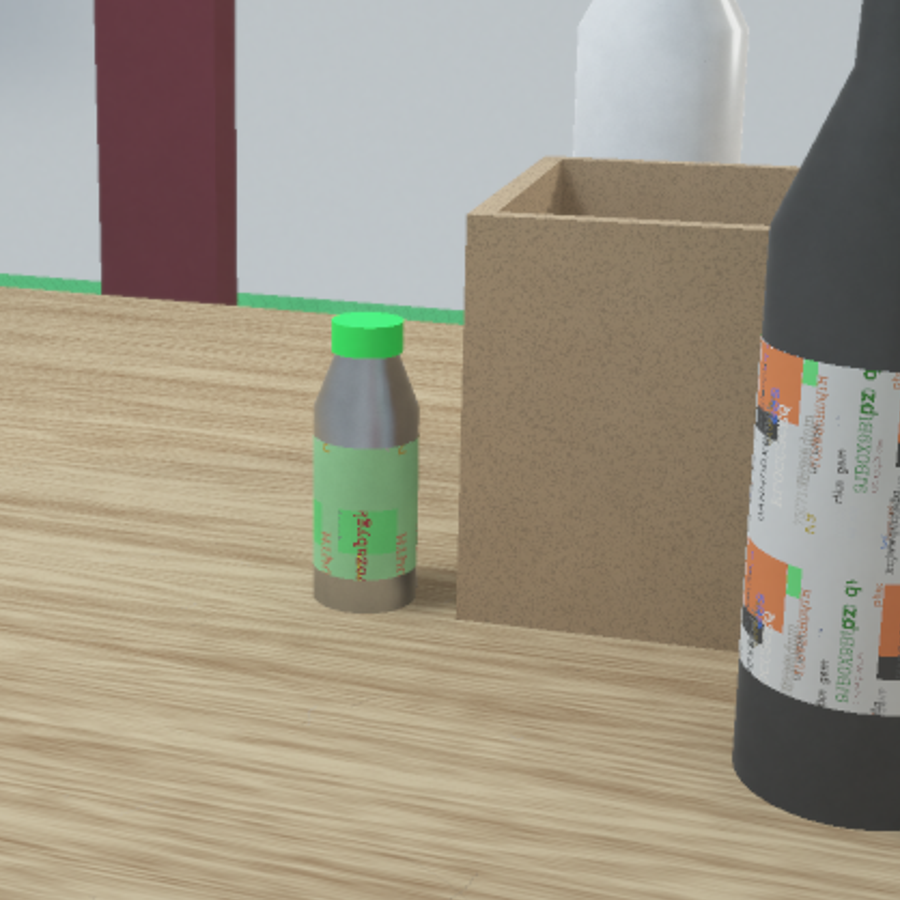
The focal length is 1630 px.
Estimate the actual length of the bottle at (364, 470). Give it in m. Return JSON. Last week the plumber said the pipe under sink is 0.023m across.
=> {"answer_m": 0.126}
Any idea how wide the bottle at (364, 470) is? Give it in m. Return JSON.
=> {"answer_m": 0.044}
